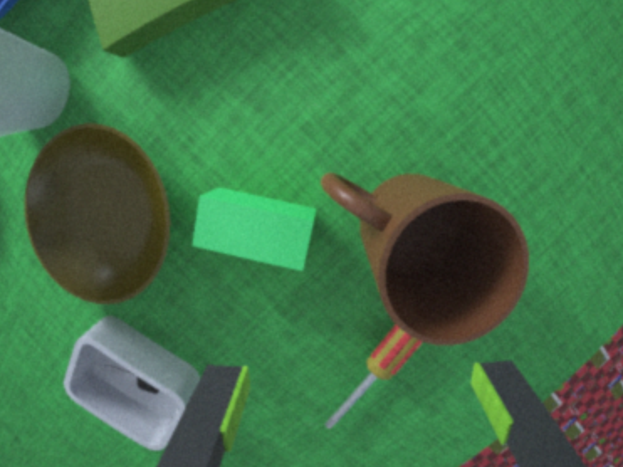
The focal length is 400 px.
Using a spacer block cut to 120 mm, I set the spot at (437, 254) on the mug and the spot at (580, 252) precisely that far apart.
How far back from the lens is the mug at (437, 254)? around 257 mm
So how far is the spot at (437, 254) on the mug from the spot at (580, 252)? 120 mm
